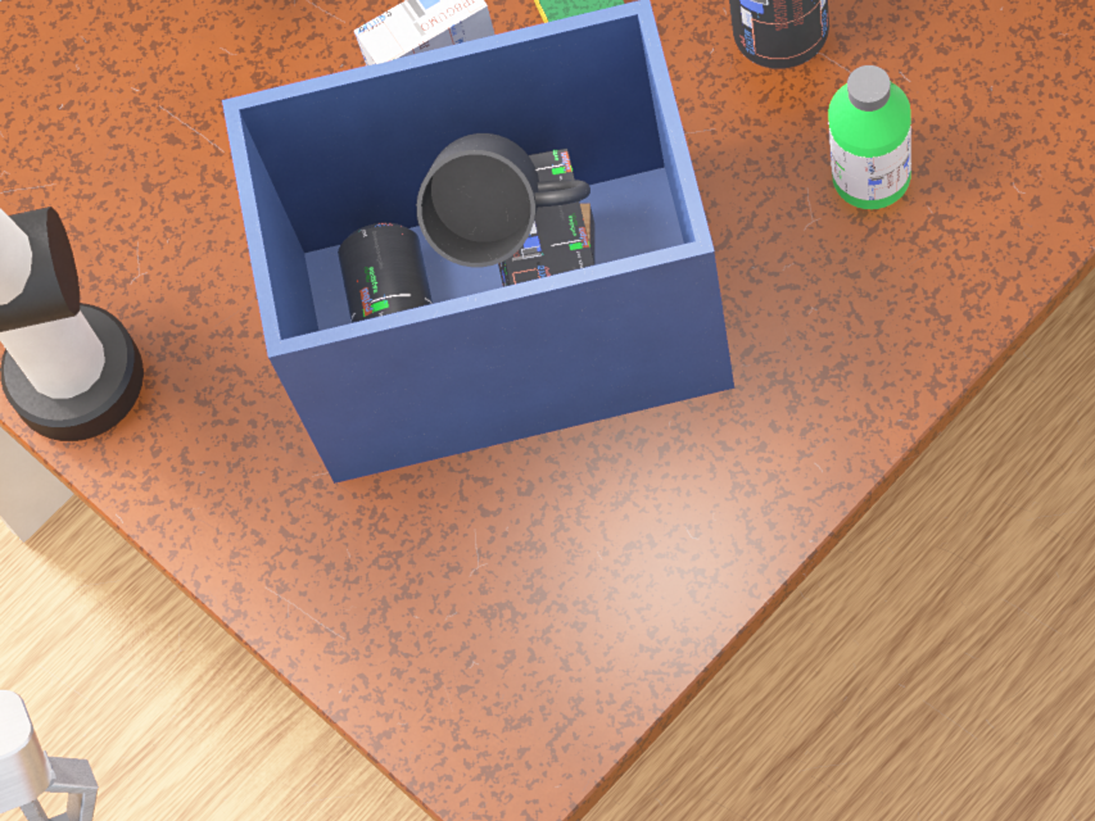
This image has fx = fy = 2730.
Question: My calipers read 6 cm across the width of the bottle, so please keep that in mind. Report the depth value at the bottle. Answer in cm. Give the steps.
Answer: Physical size = 6.0 cm (given)
Edge pixels: (829, 137), (910, 137)
Size in the image = 910 - 829 = 81 px
Depth = focal length * physical size / size in the image = 2730 * 6.0 / 81 = 202.2 cm
